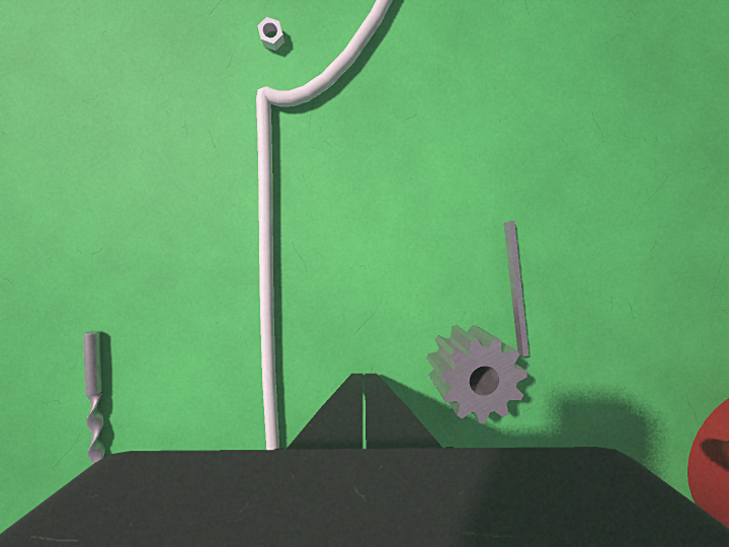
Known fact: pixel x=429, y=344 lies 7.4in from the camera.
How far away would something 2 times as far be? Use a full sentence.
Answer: Going by the figure you gave, it's 14.8in.
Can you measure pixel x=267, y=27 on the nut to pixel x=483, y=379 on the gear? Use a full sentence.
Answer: The distance from pixel x=267, y=27 on the nut to pixel x=483, y=379 on the gear is 9.2in.
